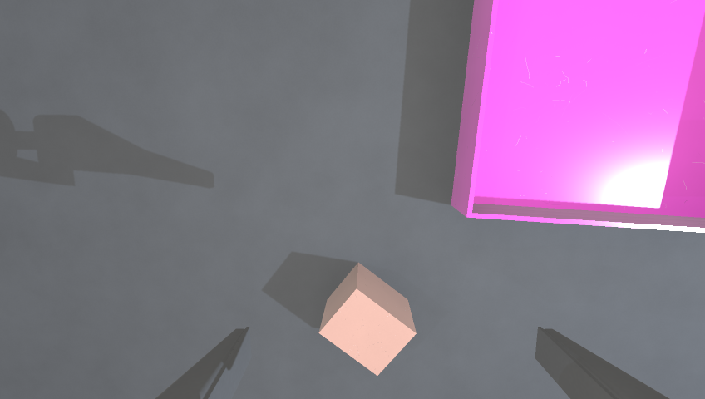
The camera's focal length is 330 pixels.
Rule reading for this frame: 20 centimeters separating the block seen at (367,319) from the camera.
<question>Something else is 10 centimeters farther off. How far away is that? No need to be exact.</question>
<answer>30 centimeters</answer>
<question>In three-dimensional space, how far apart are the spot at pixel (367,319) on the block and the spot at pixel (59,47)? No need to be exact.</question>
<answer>27 centimeters</answer>
